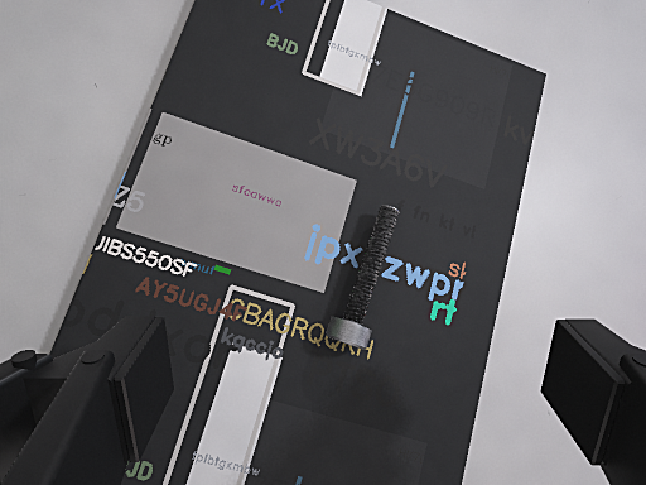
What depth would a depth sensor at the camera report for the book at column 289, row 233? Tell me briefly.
Close to 6.5 inches.

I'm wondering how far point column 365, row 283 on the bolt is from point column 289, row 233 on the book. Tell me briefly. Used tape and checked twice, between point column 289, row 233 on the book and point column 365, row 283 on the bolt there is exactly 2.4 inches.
2.4 inches

